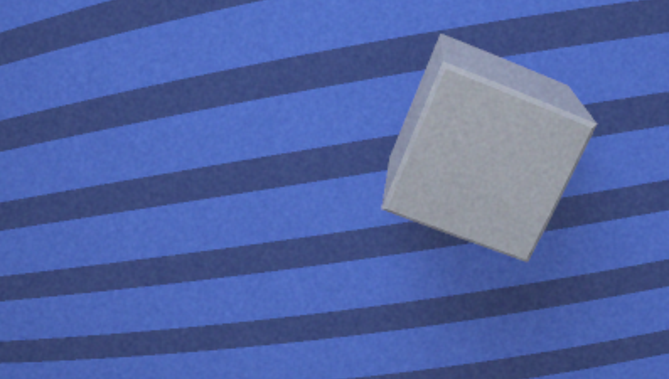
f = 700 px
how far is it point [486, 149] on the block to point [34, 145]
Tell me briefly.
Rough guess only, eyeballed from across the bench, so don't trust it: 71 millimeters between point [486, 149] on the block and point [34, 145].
I'd say 136 millimeters.

